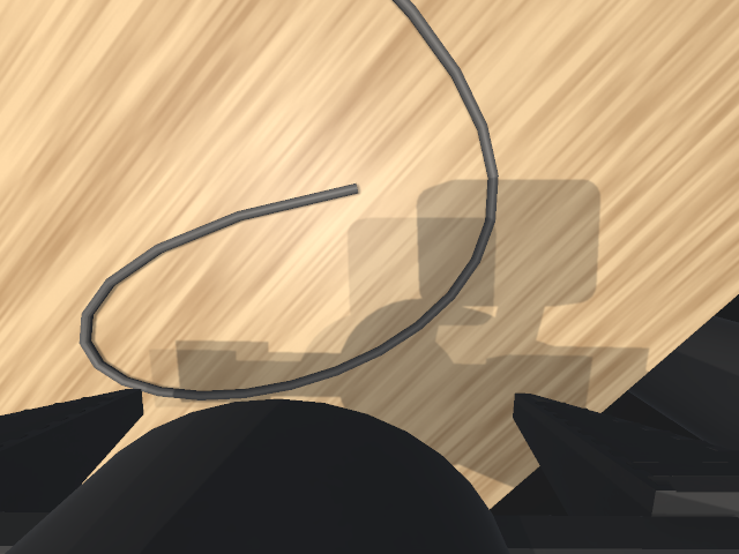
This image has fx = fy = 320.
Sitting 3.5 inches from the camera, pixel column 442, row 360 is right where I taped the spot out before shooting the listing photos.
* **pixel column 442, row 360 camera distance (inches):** 3.5
